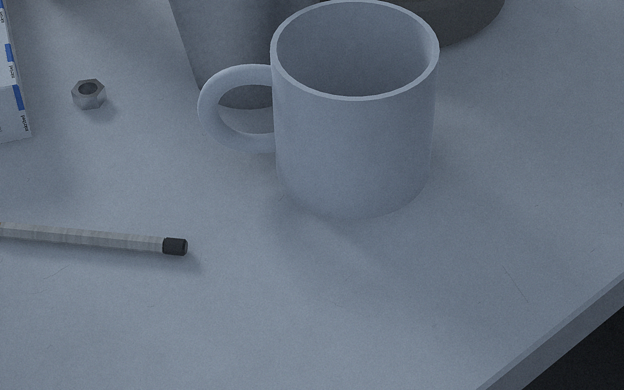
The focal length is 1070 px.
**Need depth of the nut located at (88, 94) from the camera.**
0.595 metres

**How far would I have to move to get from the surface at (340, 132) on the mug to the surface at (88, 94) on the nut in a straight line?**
0.179 metres

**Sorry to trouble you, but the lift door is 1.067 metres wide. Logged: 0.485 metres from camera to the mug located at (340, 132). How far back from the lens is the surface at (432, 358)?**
0.464 metres

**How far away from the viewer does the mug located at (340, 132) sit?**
0.485 metres

